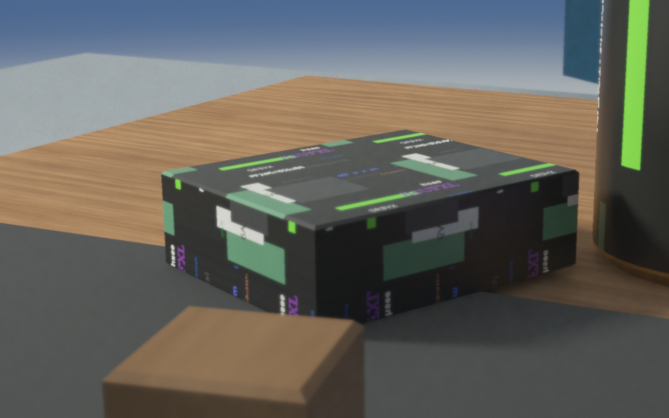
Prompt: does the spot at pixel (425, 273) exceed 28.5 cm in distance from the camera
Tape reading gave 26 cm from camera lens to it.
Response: No

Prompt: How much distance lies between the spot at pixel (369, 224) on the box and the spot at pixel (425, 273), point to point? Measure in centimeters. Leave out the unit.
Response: 2

